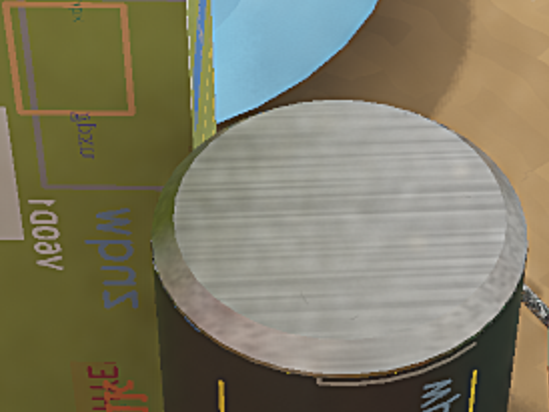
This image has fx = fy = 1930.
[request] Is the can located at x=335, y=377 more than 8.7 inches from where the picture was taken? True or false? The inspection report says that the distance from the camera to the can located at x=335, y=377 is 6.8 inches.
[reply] false
